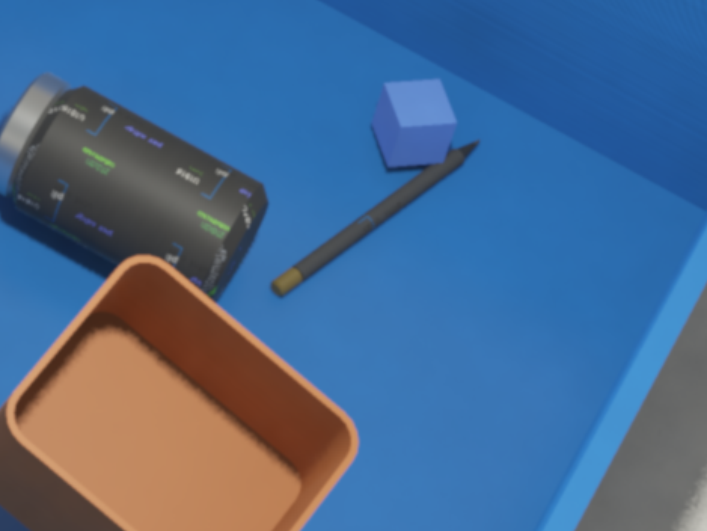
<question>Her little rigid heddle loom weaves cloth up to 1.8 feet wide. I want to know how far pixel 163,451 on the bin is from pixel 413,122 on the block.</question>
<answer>0.9 feet</answer>
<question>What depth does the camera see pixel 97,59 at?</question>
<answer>5.2 feet</answer>
